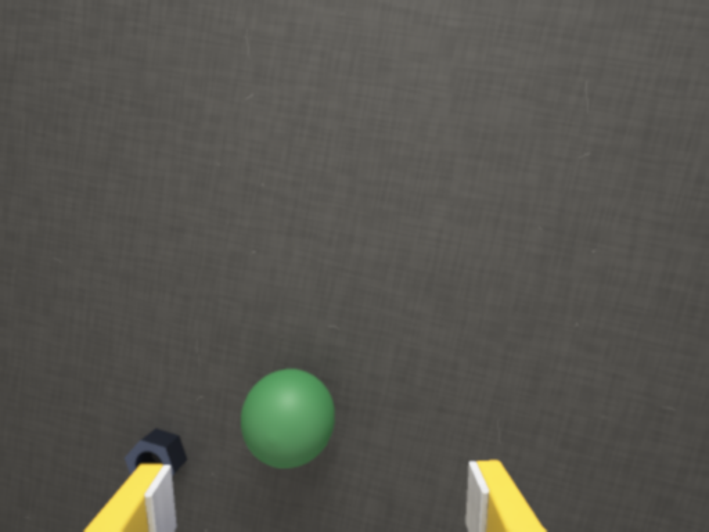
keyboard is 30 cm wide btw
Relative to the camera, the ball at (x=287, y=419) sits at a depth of 26.7 cm.
